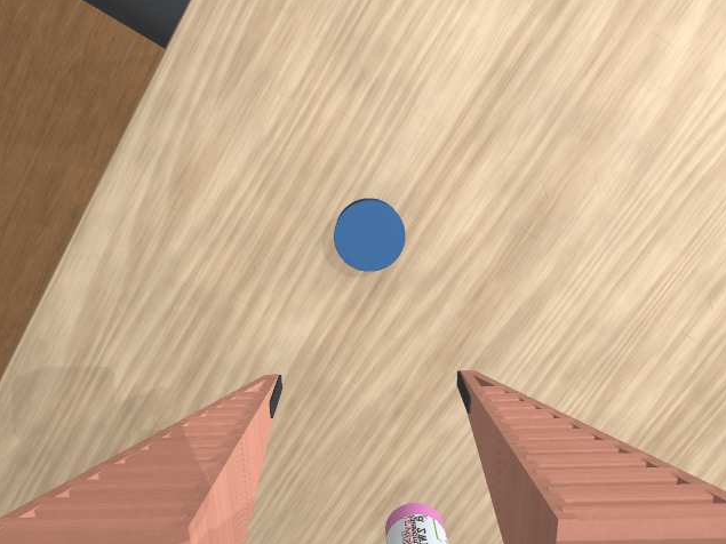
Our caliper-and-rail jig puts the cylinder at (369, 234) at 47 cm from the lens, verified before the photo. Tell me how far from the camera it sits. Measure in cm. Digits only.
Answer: 47
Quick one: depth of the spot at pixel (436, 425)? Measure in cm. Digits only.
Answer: 55.2
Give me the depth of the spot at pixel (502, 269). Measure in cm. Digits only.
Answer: 51.5
